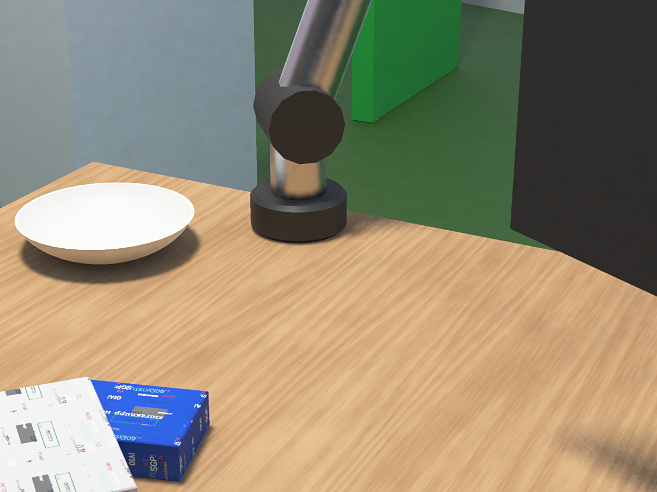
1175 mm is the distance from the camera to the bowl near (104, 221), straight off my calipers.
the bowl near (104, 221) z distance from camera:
1175 mm.
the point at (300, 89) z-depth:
1099 mm.
